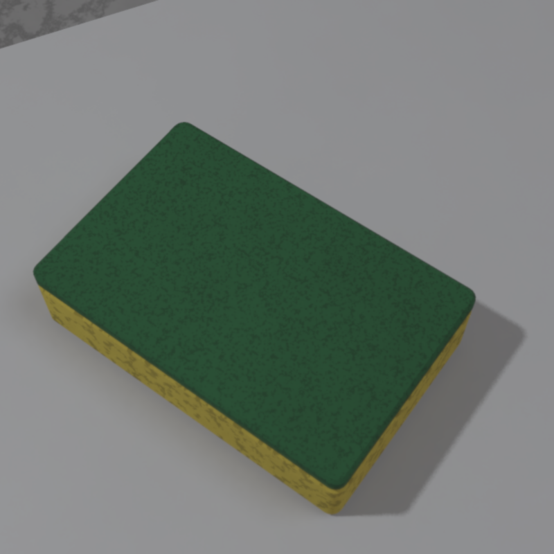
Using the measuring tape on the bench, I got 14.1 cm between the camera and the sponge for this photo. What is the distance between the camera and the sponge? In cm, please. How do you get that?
Distance = 14.1 cm (your figure)
There's nothing to calculate: the depth is 14.1 cm.
